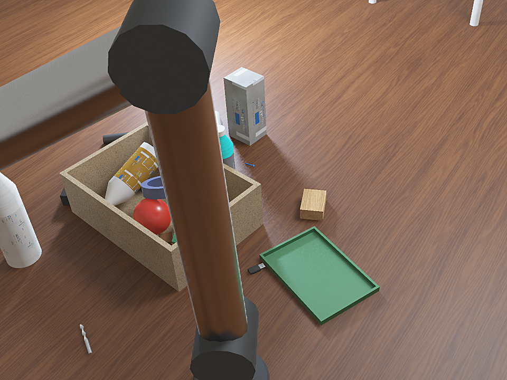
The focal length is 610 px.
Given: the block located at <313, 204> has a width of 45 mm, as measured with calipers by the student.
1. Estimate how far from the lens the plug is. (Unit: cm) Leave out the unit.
107.1
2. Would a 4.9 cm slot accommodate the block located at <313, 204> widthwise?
Yep
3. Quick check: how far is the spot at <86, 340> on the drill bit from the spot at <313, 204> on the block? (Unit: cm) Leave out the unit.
47.4
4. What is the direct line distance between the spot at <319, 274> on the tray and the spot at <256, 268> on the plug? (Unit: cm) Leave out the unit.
11
